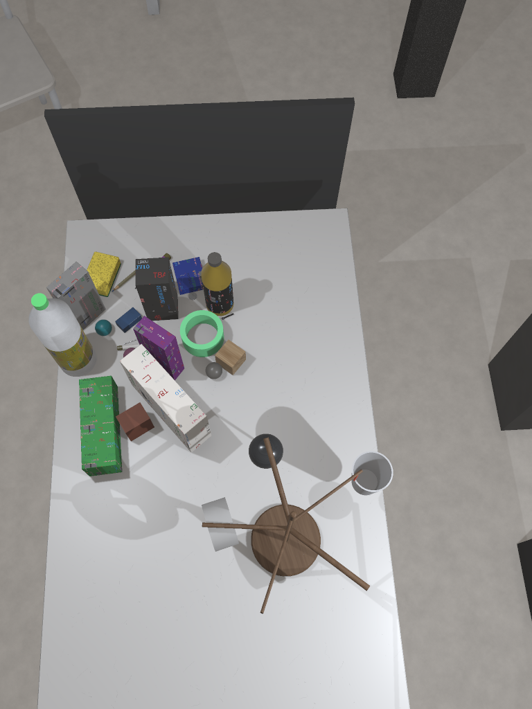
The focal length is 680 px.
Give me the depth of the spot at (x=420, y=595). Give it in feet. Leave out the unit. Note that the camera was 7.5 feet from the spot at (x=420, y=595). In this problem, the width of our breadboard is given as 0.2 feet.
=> 7.5
